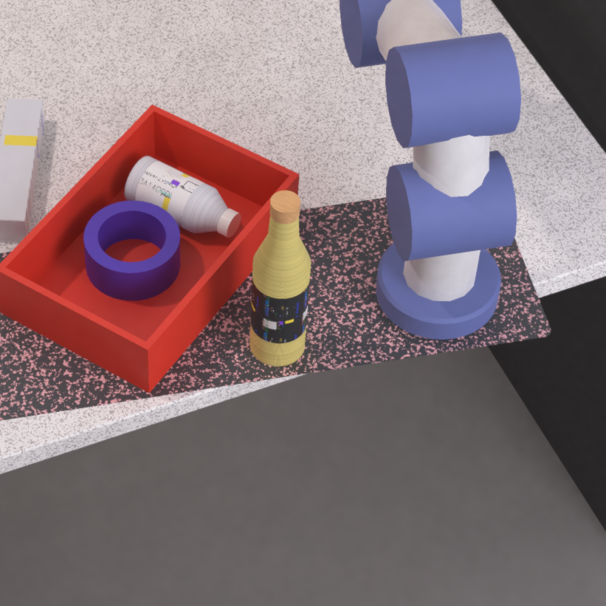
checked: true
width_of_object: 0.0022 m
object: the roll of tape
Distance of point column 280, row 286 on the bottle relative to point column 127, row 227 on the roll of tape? 0.27 m
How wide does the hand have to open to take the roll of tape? Roughly 0.1 m. The 0.0022 m figure must have the wrong number or unit.
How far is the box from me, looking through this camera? 2.2 m
